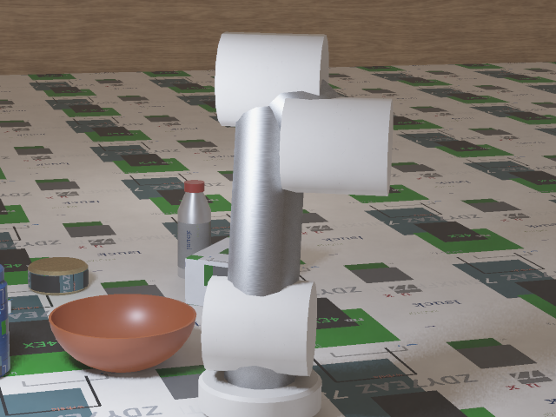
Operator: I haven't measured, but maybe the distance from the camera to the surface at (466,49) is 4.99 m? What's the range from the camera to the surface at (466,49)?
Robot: 4.61 m
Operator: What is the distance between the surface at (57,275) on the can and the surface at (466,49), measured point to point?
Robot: 3.04 m
